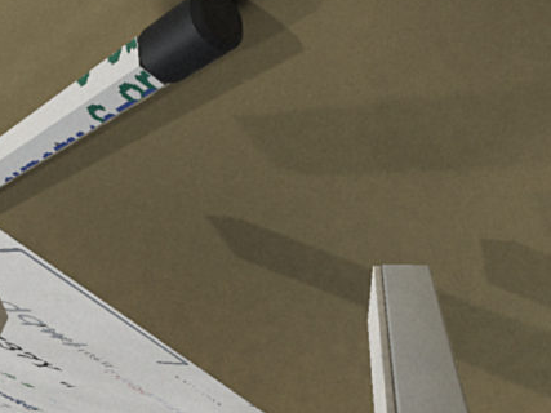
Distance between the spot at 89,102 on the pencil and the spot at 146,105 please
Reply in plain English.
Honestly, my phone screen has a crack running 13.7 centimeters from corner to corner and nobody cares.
I'd say 1.3 centimeters.

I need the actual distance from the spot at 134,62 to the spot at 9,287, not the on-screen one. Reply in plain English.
About 14.9 centimeters.

